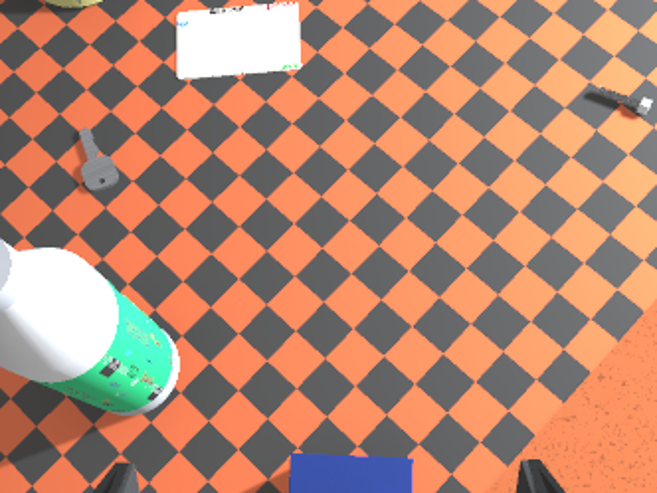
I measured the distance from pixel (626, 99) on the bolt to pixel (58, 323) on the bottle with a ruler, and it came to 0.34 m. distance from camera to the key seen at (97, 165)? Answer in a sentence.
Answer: That's 0.457 m.
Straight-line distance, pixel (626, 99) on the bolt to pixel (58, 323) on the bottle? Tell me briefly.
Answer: According to the information above, 0.34 m.
